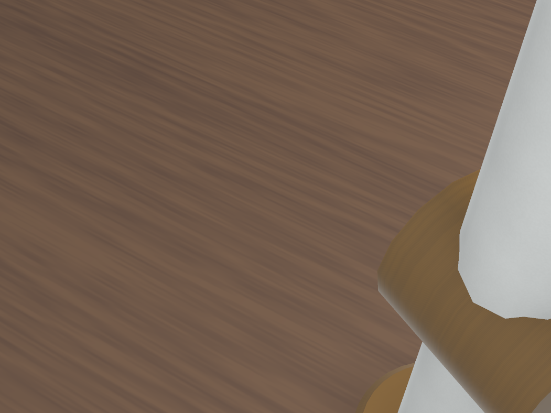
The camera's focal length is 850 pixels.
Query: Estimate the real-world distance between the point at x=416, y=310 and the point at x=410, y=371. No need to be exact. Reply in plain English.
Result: Somewhere around 14 centimetres.
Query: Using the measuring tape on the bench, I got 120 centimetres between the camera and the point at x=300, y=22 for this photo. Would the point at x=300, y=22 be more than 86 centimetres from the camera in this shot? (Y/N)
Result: Y
